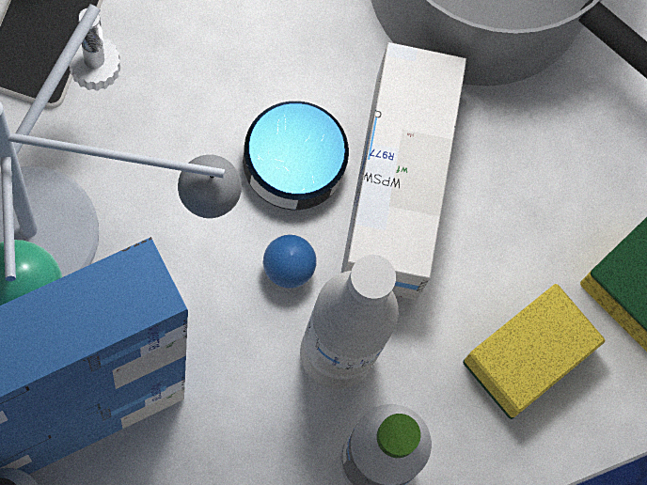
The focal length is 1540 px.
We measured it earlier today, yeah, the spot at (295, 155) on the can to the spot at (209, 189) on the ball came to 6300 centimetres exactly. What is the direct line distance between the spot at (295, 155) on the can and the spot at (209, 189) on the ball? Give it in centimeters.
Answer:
6300 centimetres can't be right. It looks like about 24 centimetres.
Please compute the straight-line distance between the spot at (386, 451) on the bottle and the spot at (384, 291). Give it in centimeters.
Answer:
Just about 14 centimetres.
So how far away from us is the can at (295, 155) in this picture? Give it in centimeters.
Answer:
Around 124 centimetres.
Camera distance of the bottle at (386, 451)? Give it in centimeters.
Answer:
Maybe 109 centimetres.
